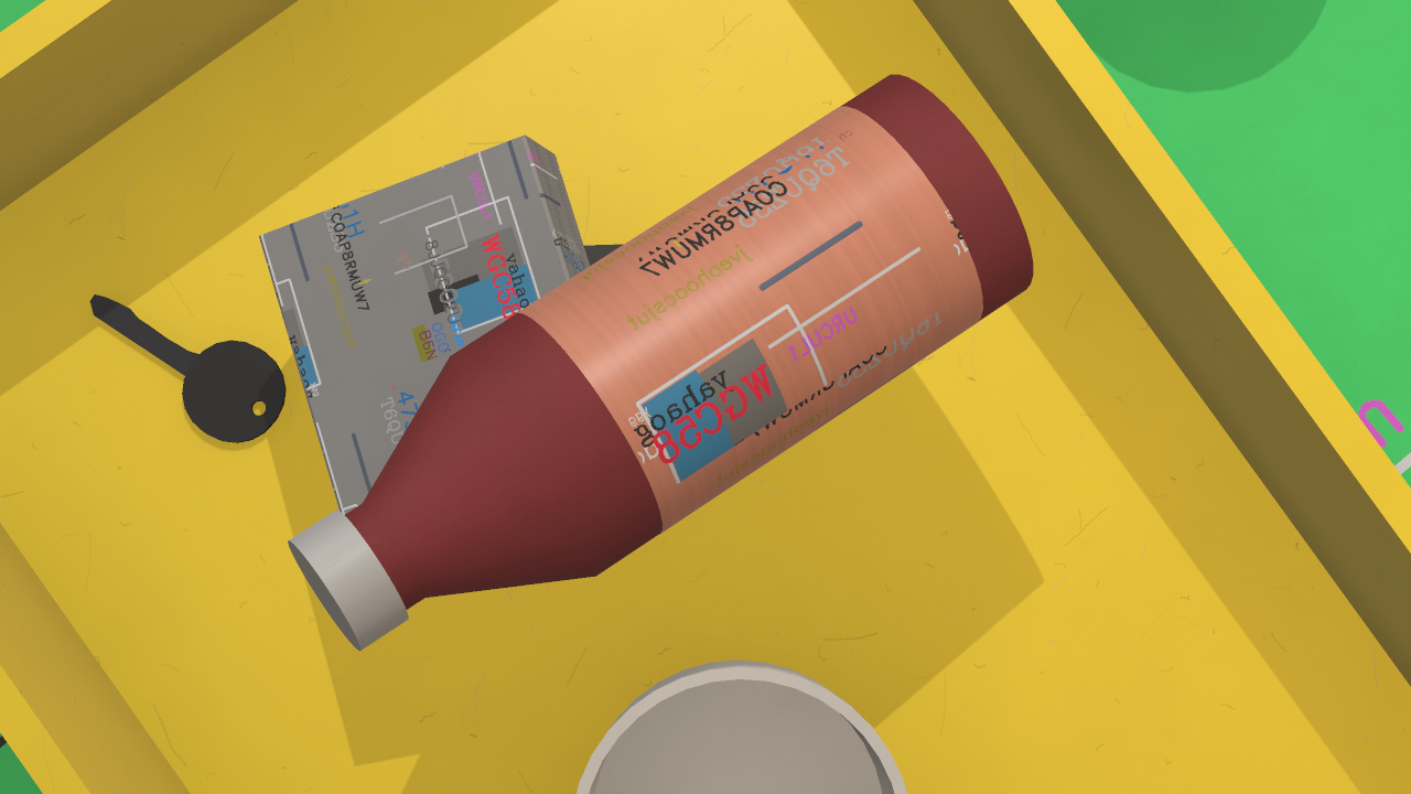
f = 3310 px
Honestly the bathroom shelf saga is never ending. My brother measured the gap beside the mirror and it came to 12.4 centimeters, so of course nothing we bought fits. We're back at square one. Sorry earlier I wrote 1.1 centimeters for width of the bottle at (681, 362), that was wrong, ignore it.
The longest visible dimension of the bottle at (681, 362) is 18.3 centimeters.
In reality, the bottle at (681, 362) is 6 centimeters wide.
